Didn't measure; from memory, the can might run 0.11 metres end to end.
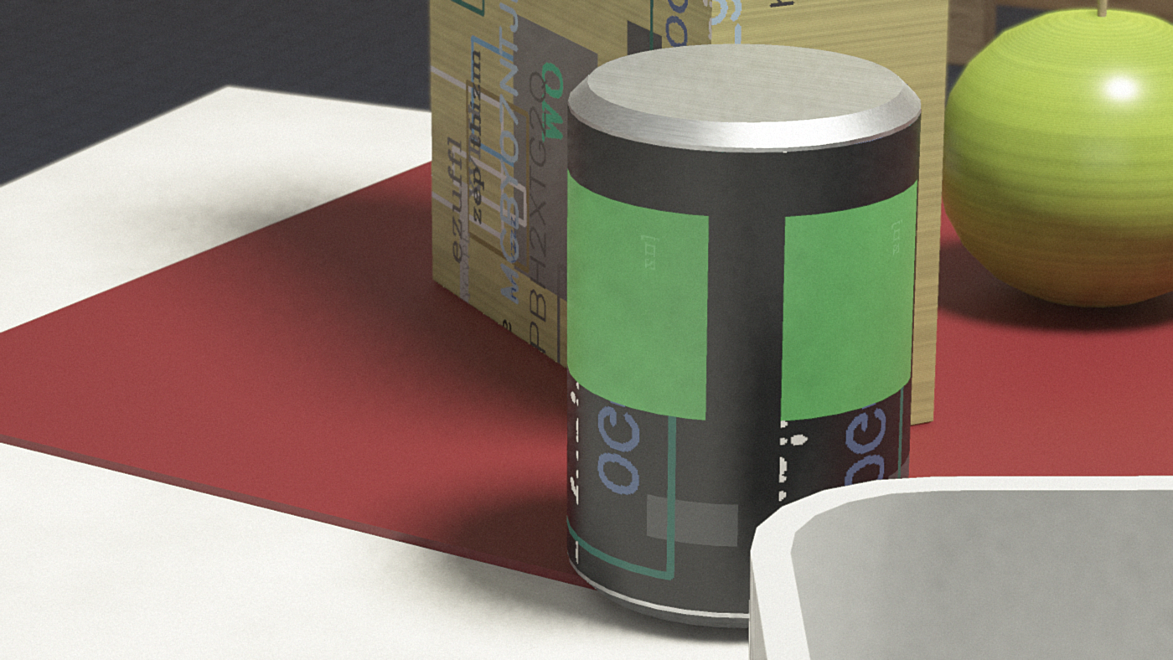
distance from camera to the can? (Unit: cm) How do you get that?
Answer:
True size ~ 12.6 cm
Edges: (744, 44), (744, 627)
Apparent size = 627 - 44 = 583 px
Focal length ~ 3590 px
Distance from the camera = focal length * true size / apparent size = 3590 * 12.6 / 583 = 77.6 cm
